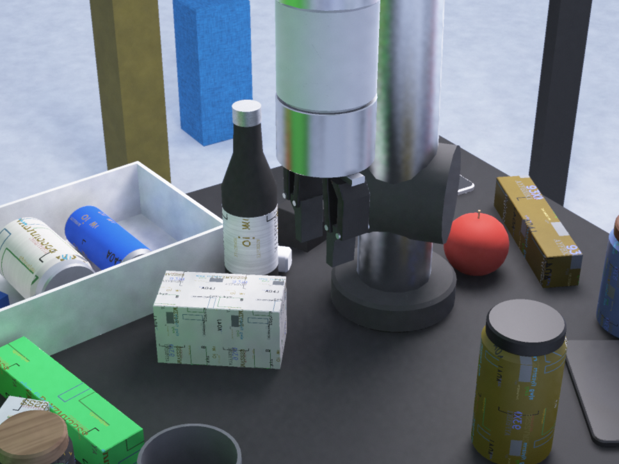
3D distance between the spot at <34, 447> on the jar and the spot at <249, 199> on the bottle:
40.9cm
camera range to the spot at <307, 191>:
85.1cm
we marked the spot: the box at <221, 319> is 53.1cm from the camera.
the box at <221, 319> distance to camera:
53.1cm
